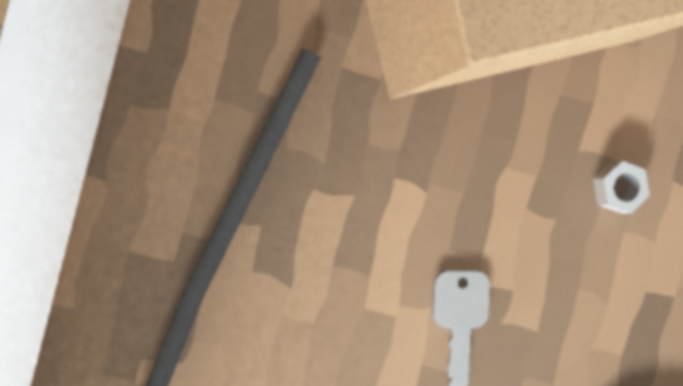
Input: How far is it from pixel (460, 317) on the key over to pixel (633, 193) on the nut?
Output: 76 millimetres
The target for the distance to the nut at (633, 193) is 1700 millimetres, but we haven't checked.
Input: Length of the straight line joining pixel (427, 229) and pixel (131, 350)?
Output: 103 millimetres
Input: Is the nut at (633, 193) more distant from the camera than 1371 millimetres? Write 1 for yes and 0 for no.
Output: 0
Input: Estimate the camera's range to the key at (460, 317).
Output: 283 millimetres
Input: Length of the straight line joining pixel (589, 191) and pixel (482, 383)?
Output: 77 millimetres
